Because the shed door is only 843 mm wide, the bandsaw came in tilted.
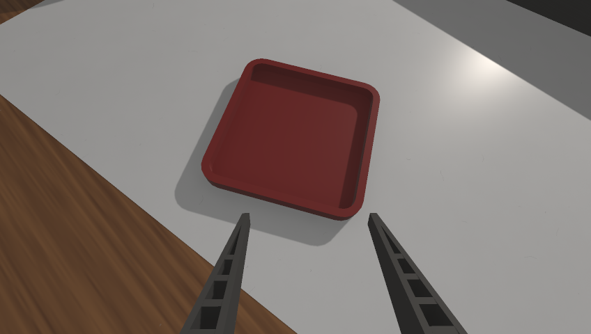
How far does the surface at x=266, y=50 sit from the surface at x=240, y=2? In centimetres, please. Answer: 7.4 cm
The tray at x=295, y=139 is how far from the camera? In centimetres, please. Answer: It's about 20.9 cm away.
